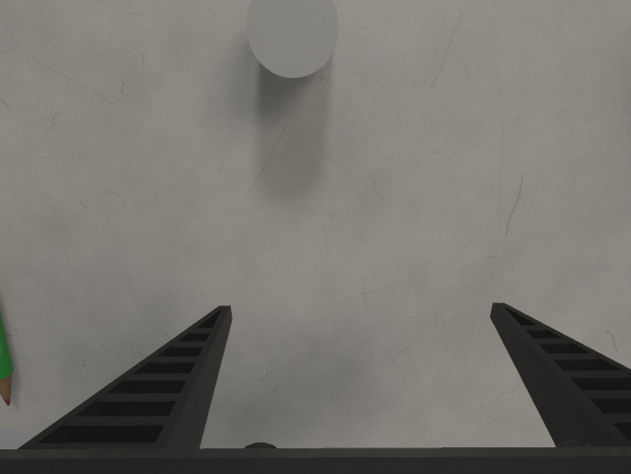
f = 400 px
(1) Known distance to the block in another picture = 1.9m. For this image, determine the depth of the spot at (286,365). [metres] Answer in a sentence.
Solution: Seen from the camera, the spot at (286,365) lies at a depth of 0.176m.
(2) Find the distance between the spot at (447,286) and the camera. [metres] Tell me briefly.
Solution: The camera is separated from the spot at (447,286) by 0.16m.
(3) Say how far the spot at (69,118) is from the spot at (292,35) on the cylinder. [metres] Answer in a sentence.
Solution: The segment joining the spot at (292,35) on the cylinder and the spot at (69,118) has a length of 0.085m.
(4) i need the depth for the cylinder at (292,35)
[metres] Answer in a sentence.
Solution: Relative to the camera, the cylinder at (292,35) sits at a depth of 0.101m.
